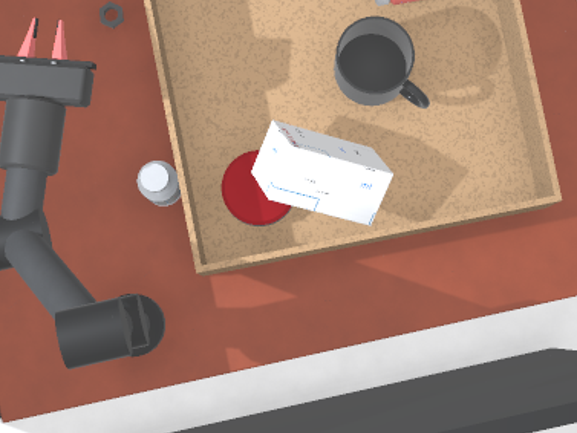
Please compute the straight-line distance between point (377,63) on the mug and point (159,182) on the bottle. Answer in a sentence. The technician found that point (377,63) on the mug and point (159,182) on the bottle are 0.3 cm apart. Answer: 0.3 cm can't be right. It looks like about 0.3 metres.
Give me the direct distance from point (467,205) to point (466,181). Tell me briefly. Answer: About 0.03 metres.
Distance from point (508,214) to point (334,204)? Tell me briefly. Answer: Estimated: 0.21 metres.
